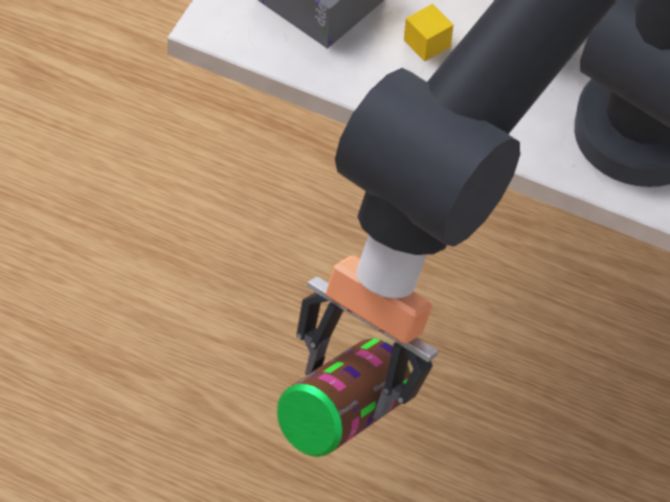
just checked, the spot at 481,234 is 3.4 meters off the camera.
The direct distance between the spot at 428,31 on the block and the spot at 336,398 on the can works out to 0.5 meters.
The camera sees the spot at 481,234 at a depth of 3.4 meters.
